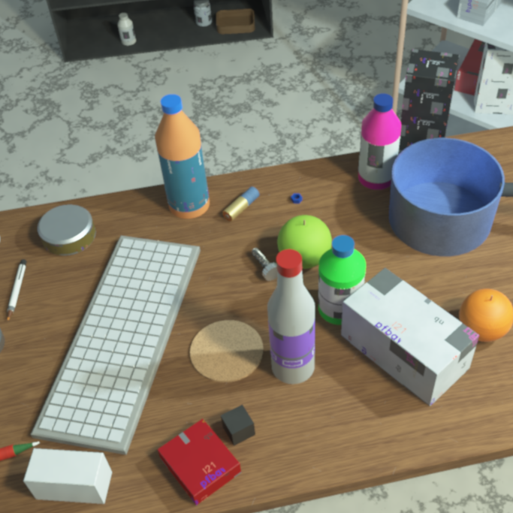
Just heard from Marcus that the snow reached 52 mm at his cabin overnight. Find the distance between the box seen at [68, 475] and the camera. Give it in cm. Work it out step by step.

True size ≈ 6.3 cm
Endpoints: (66, 500), (69, 451)
Size in pixels = √((69 - 66)² + (500 - 451)²) = 49 px
Focal length ≈ 780 px
Depth = focal length × true size / size in pixels = 780 × 6.3 / 49 = 100.3 cm
